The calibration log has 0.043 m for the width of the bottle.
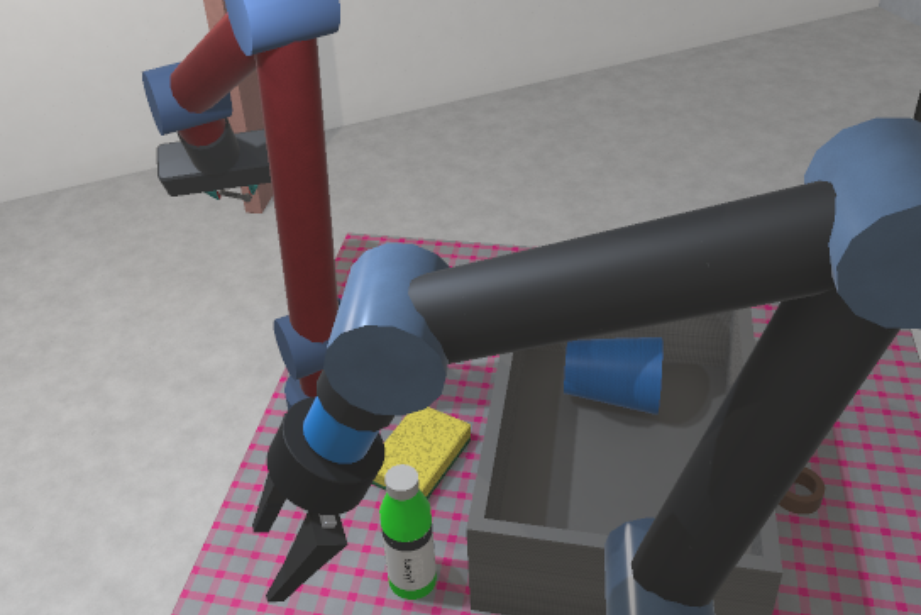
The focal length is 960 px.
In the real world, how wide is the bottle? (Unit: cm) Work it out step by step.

Actual size ≈ 4.3 cm, as given
So the width is 4.3 cm.
